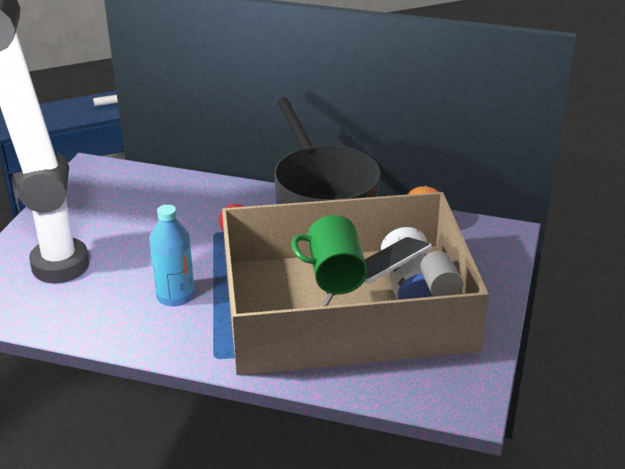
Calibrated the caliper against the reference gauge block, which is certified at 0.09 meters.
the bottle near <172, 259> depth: 1.62 meters
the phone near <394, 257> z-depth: 1.61 meters
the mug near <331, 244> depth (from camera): 1.54 meters
